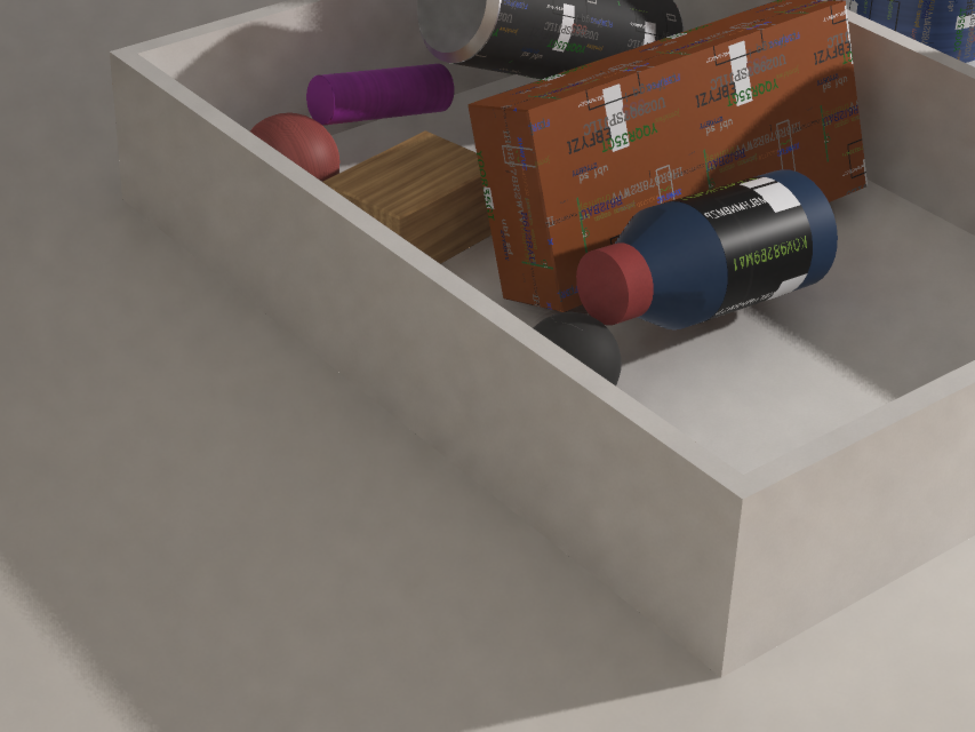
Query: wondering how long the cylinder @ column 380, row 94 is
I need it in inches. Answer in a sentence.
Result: The span of the cylinder @ column 380, row 94 along its longest direction is 2.8 in.
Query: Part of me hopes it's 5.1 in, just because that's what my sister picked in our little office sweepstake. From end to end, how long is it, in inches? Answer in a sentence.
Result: The span of the cylinder @ column 380, row 94 along its longest direction is 2.8 in.
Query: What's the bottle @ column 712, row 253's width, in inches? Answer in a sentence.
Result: Measured across, the bottle @ column 712, row 253 comes to 1.9 in.
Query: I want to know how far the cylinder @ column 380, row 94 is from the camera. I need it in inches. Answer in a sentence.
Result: In camera coordinates, the cylinder @ column 380, row 94 has a depth of 35.8 in.
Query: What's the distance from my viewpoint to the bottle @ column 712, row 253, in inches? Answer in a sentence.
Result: The distance between the lens and the bottle @ column 712, row 253 is 30.5 in.
